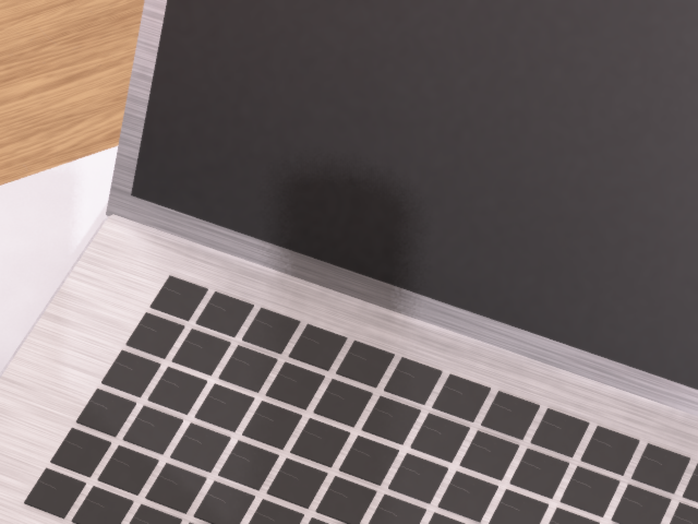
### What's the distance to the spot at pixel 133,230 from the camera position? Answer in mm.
It's 1021 millimeters away.

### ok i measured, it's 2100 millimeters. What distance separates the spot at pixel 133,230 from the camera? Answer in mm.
It's 2100 millimeters away.

